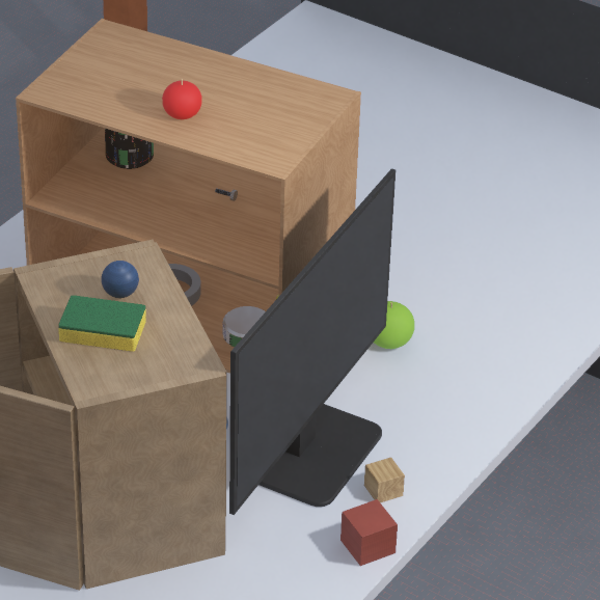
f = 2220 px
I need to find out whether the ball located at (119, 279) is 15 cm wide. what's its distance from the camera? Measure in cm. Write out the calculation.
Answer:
True span ≈ 5.6 cm
Edges: (101, 279), (138, 279)
Span in the image = 138 − 101 = 37 px
Distance from the camera = focal length × true span ÷ span in the image = 2220 × 5.6 ÷ 37 = 336.0 cm
